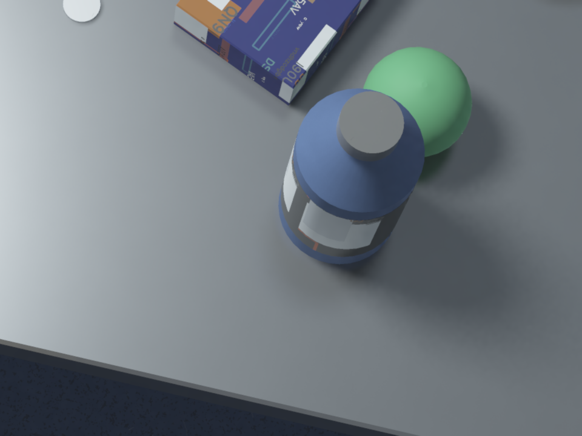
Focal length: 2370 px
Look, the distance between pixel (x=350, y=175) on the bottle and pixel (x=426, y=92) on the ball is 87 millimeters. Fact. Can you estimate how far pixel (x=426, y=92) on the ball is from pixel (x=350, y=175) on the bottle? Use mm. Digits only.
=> 87
